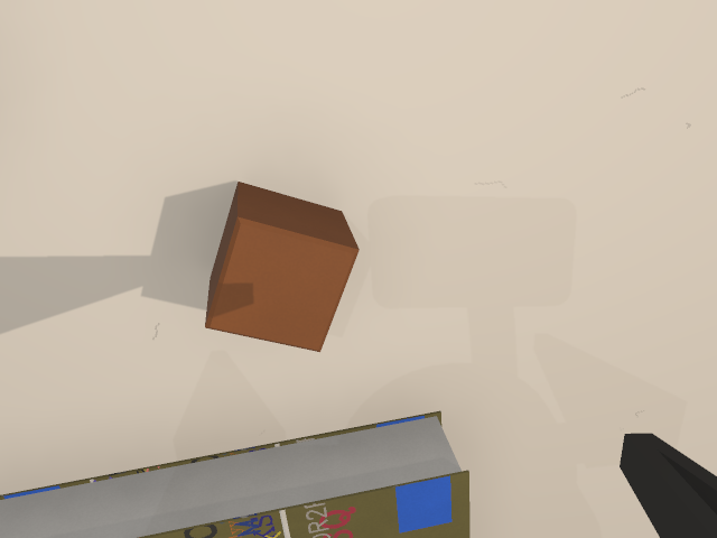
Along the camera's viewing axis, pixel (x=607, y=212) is 22.2 centimetres out.
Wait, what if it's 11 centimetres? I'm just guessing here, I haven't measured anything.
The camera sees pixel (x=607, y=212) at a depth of 22.2 centimetres.
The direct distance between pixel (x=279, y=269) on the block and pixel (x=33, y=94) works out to 8.7 centimetres.
